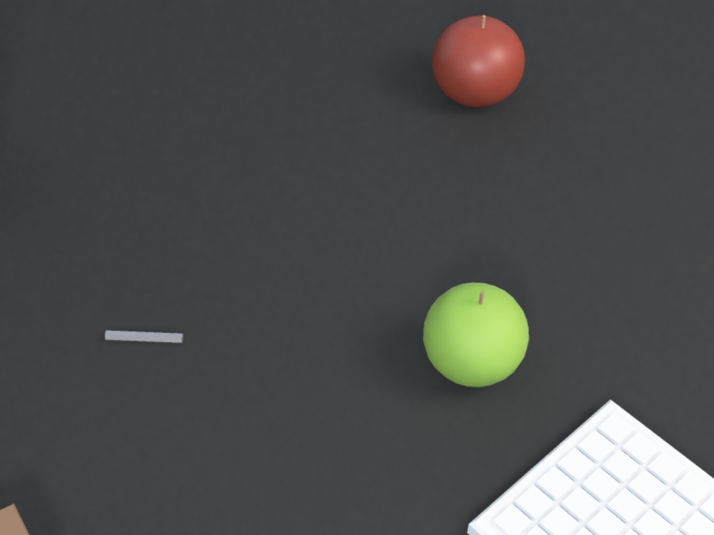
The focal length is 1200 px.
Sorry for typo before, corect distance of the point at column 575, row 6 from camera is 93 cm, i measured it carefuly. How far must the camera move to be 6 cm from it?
87 cm
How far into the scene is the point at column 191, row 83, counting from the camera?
85.8 cm
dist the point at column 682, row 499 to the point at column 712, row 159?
28.5 cm
